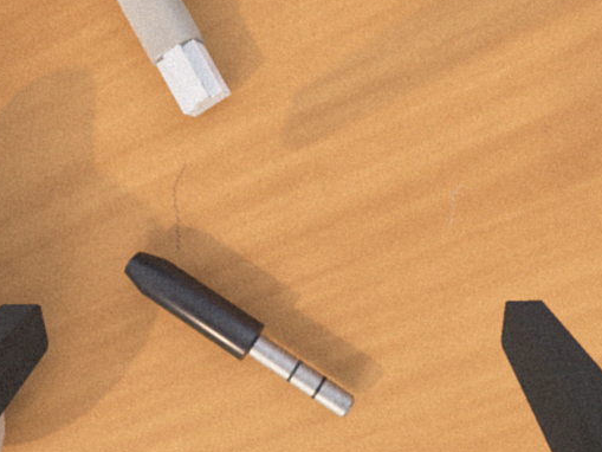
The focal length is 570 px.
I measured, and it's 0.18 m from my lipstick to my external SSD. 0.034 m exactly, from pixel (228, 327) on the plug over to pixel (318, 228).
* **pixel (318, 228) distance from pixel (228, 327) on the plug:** 0.034 m
